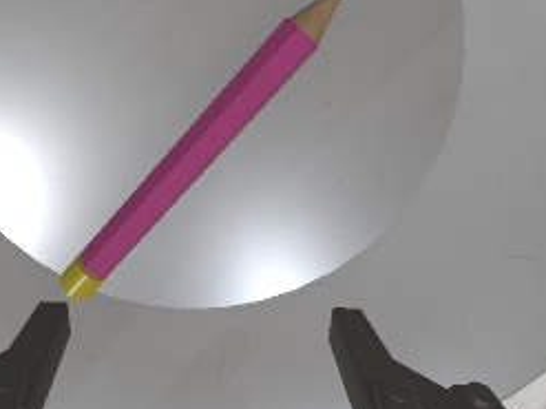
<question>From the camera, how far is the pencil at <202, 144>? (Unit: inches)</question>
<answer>about 4.4 inches</answer>
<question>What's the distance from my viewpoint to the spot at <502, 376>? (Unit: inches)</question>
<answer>about 5.9 inches</answer>
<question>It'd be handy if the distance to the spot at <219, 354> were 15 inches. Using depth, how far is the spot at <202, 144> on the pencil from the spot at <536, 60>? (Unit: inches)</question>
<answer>about 3.2 inches</answer>
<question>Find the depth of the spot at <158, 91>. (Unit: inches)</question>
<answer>about 4.4 inches</answer>
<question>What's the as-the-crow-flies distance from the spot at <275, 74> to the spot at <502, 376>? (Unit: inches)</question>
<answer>about 4.2 inches</answer>
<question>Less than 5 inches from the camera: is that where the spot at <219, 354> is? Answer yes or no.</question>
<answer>no</answer>
